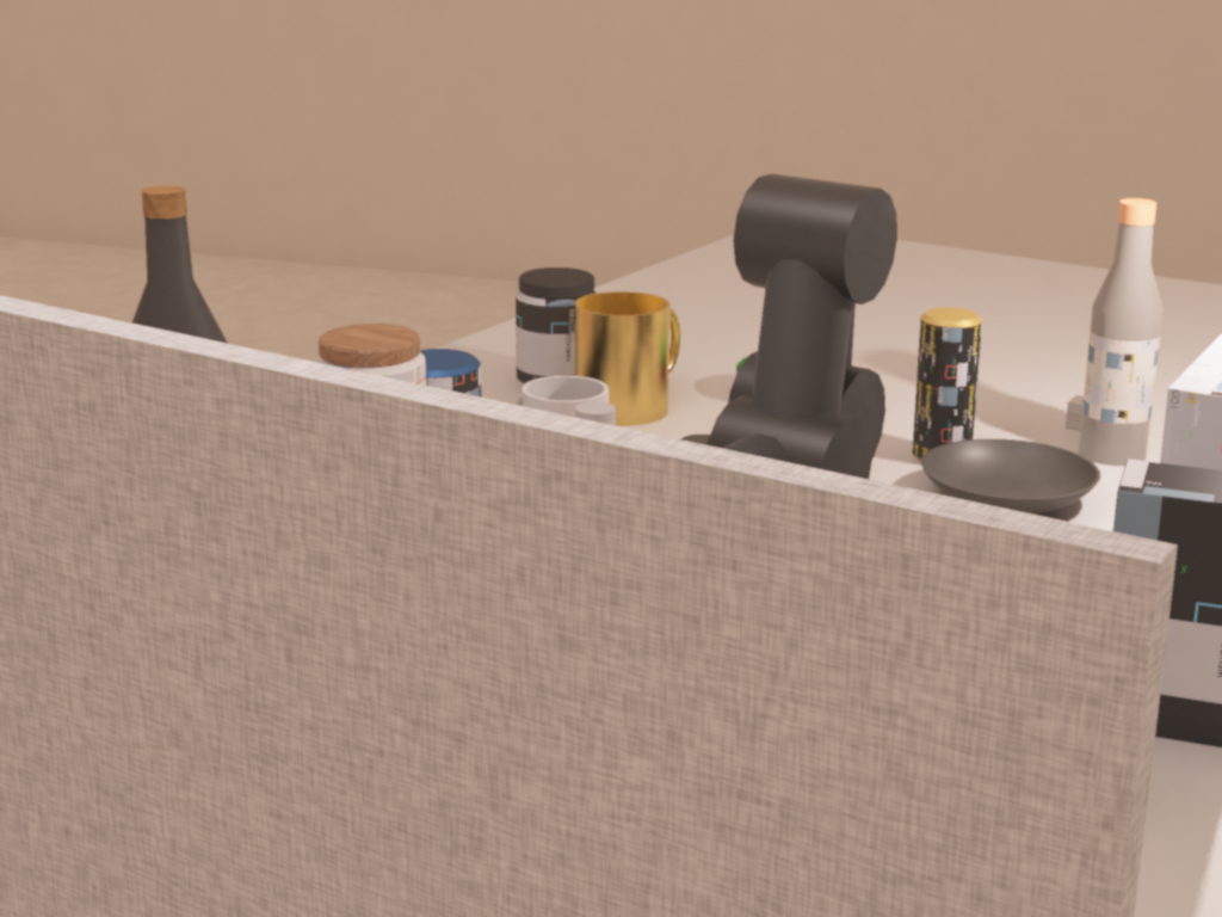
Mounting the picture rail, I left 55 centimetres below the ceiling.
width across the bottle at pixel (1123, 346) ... 6 centimetres
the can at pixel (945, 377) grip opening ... 5 centimetres
